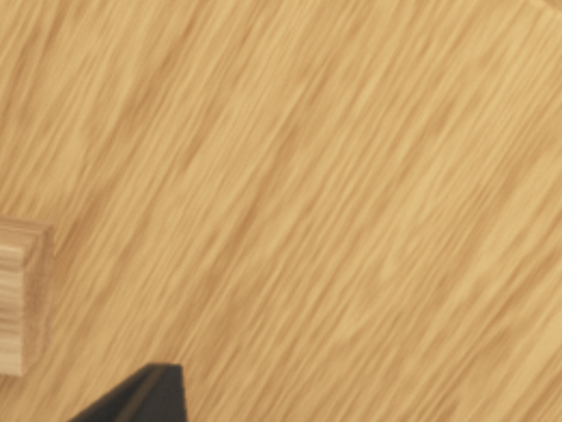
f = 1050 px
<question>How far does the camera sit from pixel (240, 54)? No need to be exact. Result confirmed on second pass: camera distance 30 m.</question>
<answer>I think there's been a mix-up: it looks like 30 centimetres, not 30 m.</answer>
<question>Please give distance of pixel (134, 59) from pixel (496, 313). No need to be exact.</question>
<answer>12 centimetres</answer>
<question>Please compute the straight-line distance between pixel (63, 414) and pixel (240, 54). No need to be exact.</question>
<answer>13 centimetres</answer>
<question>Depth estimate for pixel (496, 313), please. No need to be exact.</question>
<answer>31 centimetres</answer>
